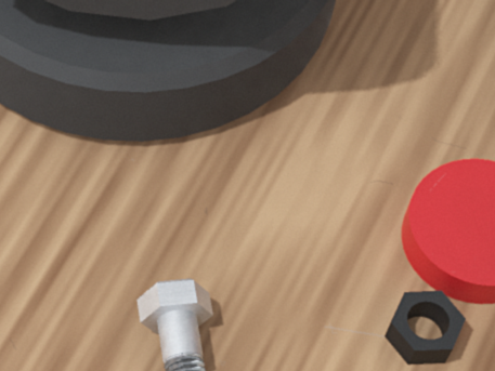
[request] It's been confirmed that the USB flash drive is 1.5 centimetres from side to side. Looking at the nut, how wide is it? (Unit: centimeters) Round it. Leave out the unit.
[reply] 2
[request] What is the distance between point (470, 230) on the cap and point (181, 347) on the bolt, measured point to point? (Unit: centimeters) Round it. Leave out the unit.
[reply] 10
